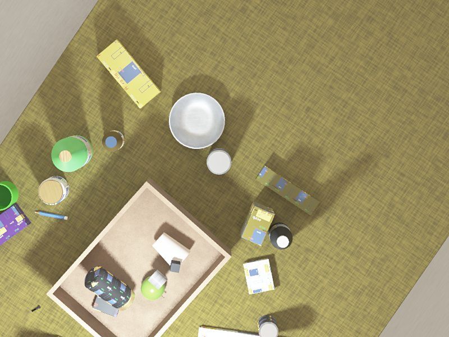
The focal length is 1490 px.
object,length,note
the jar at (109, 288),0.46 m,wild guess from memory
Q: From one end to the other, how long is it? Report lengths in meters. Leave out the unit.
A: 0.15
